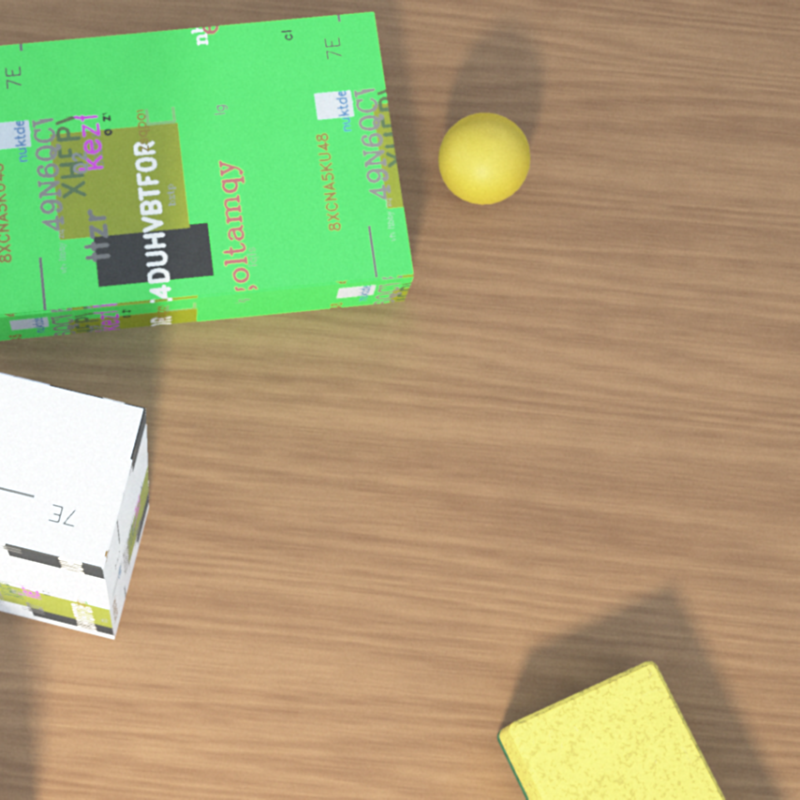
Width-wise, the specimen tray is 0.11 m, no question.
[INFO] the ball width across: 0.042 m
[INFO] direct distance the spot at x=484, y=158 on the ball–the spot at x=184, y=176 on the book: 0.138 m
